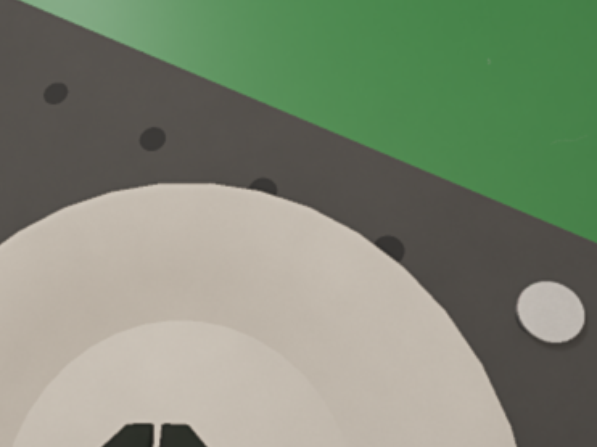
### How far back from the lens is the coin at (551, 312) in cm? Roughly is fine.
20 centimetres

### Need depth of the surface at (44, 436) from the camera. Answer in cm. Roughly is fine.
19 centimetres

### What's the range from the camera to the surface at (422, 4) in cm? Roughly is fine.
25 centimetres

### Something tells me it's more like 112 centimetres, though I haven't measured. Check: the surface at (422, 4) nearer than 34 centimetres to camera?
yes

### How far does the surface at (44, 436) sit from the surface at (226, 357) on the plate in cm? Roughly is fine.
6 centimetres

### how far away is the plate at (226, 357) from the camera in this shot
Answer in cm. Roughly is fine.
20 centimetres

